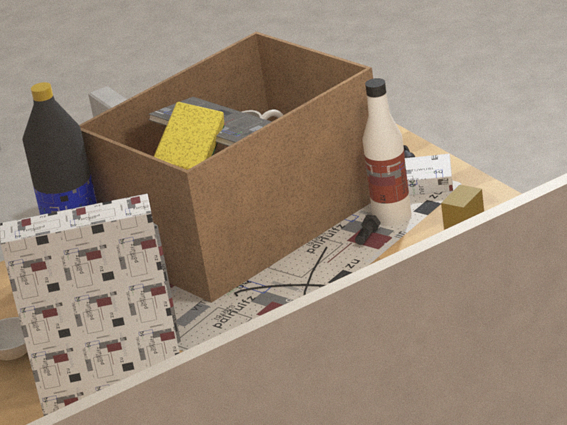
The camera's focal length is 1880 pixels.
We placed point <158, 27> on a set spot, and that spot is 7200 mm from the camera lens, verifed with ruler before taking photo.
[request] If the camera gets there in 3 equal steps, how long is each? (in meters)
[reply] That comes to 2.4 meters.
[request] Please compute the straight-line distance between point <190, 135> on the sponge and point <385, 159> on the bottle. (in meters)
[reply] Straight line: 0.39 meters.
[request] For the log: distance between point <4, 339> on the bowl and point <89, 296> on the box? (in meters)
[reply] 0.49 meters
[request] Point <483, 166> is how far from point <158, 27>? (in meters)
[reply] Straight line: 1.79 meters.
